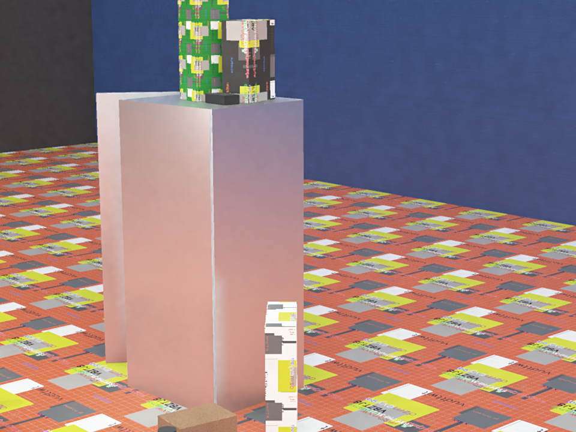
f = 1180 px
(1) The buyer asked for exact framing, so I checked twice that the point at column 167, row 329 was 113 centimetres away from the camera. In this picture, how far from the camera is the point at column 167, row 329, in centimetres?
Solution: 113
